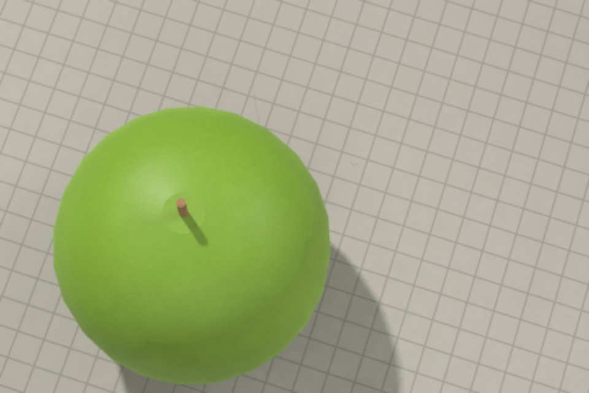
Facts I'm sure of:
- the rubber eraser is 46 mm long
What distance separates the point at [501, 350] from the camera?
433 mm
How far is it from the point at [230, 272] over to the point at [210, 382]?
44 mm
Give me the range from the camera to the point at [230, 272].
368 mm
